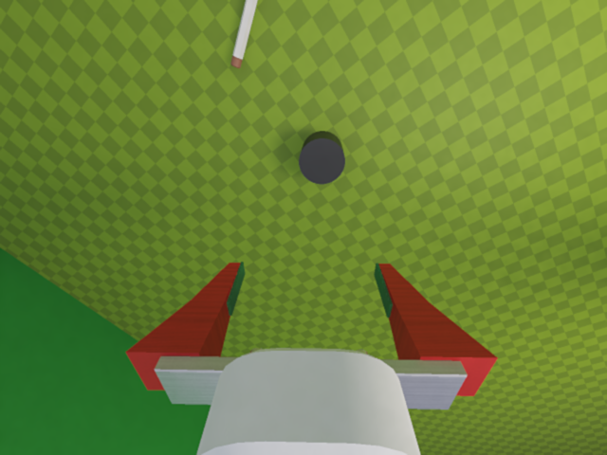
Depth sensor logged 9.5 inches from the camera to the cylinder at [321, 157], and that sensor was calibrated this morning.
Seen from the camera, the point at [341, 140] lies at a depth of 10.5 inches.
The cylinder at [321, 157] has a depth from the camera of 9.5 inches.
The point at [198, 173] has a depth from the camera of 11.7 inches.
